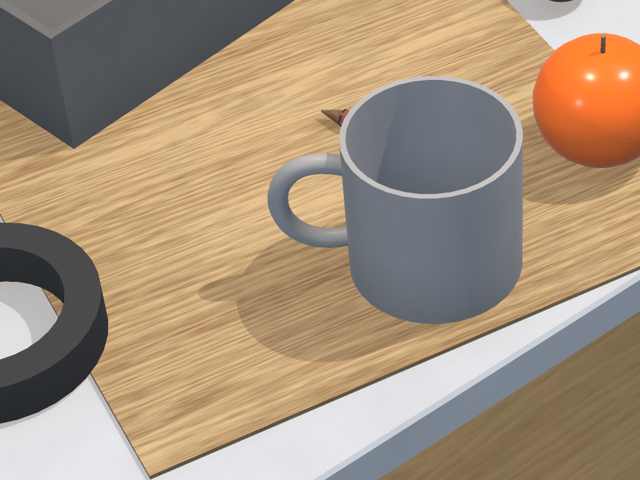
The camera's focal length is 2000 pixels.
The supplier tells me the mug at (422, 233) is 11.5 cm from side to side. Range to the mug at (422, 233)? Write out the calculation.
Real size = 11.5 cm (as stated)
Endpoints: (342, 123), (520, 269)
Apparent size = √((520 - 342)² + (269 - 123)²) = 230 px
Distance = focal length × real size / apparent size = 2000 × 11.5 / 230 = 100.0 cm
